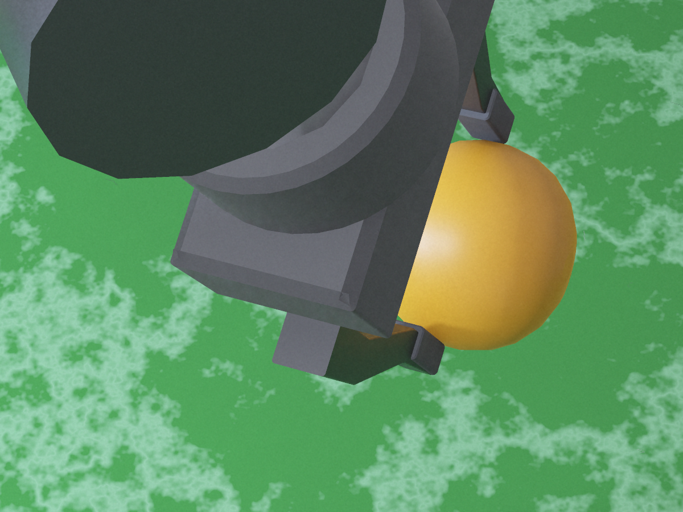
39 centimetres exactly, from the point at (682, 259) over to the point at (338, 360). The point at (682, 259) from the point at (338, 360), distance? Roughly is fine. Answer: 39 centimetres
